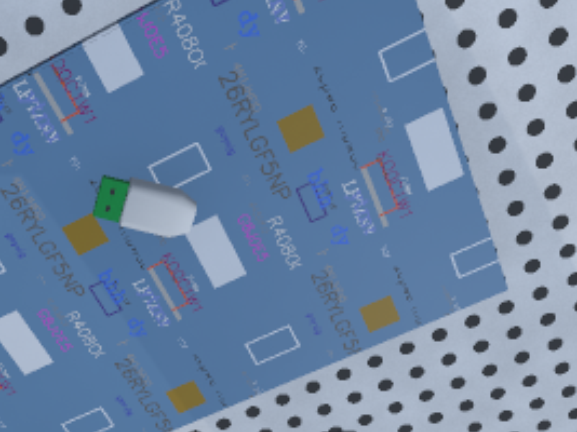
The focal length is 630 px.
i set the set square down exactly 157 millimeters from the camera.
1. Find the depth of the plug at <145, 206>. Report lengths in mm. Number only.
200
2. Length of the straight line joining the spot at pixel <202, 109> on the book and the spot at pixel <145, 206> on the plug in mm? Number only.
36
